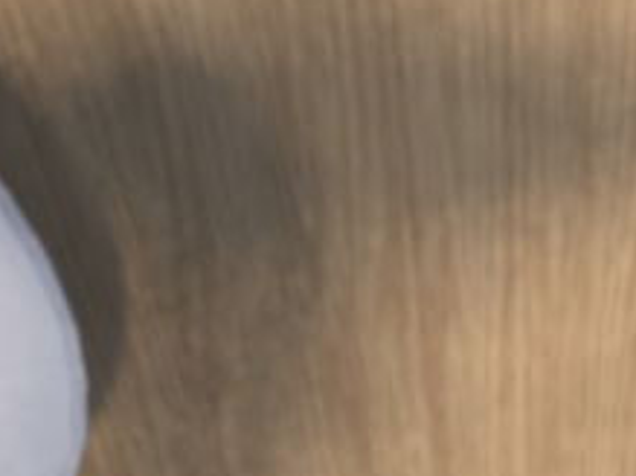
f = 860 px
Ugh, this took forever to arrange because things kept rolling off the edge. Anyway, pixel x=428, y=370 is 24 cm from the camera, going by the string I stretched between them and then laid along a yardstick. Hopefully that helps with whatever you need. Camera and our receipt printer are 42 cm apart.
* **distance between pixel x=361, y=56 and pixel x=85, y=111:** 7 cm
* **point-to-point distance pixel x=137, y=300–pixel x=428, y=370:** 8 cm
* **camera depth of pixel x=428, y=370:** 24 cm
